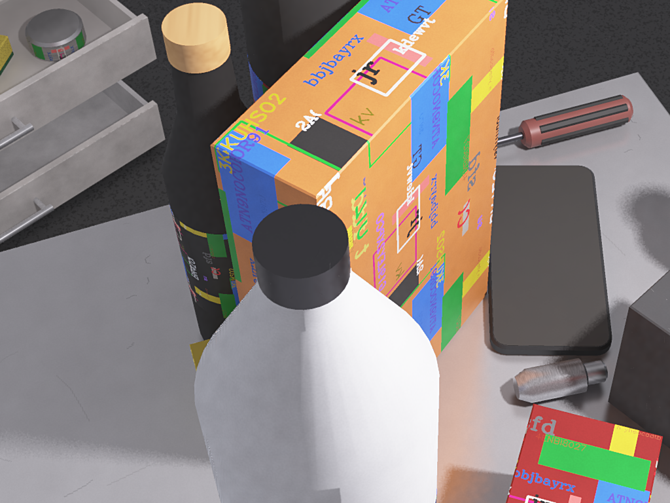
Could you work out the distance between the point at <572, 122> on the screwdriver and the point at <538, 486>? 0.308 m
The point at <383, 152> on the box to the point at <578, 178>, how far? 0.297 m
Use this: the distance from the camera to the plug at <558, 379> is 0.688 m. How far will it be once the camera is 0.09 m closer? 0.598 m
